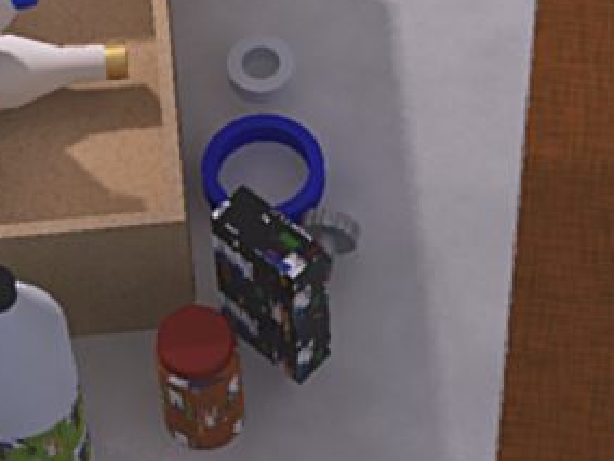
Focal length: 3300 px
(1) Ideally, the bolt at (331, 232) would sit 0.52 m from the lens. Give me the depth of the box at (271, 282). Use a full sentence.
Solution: The box at (271, 282) has a depth from the camera of 2.48 m.
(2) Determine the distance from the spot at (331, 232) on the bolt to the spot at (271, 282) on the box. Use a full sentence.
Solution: A string stretched from the spot at (331, 232) on the bolt to the spot at (271, 282) on the box would measure 0.15 m.
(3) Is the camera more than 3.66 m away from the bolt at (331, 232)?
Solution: no
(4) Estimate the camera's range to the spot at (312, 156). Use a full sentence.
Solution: The camera is separated from the spot at (312, 156) by 2.67 m.
